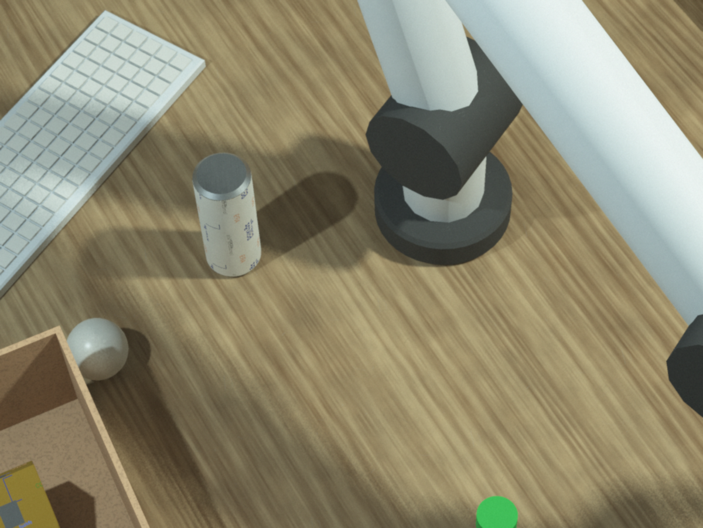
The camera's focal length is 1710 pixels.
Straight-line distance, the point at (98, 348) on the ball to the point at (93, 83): 34 centimeters.
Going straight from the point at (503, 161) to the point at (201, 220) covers 32 centimeters.
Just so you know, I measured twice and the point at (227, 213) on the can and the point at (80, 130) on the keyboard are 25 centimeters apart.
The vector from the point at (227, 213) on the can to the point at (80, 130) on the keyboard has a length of 25 centimeters.
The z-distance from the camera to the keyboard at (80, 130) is 171 centimeters.
